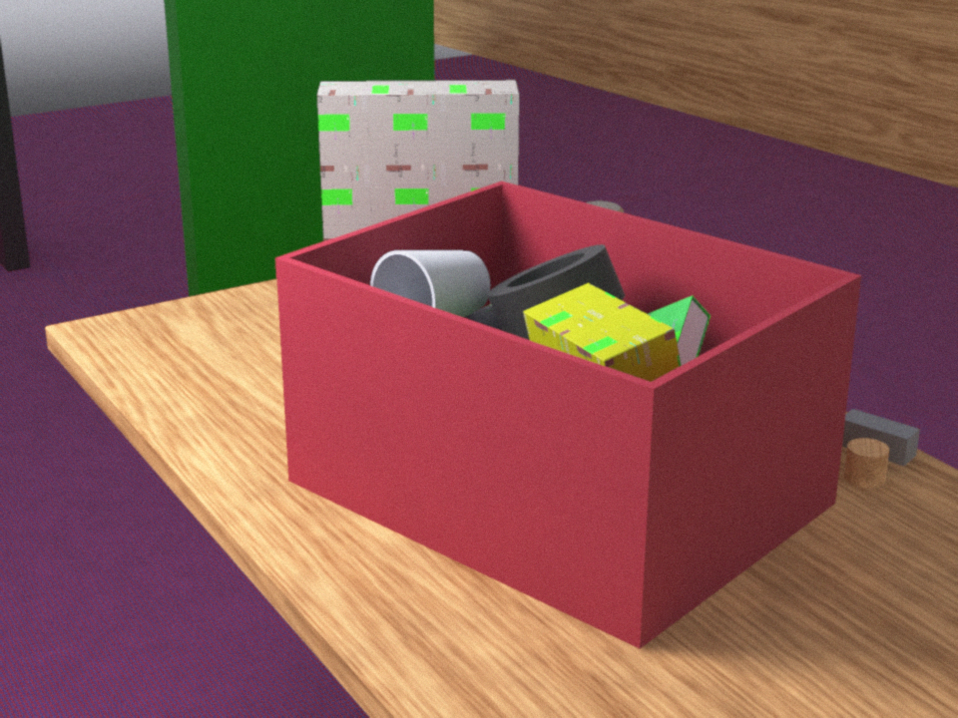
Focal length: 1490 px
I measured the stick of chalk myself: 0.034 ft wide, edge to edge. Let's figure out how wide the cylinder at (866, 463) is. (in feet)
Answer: The cylinder at (866, 463): about 0.1 ft.
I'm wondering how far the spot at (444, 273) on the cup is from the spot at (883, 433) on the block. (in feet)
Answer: My estimate is 1.5 ft.
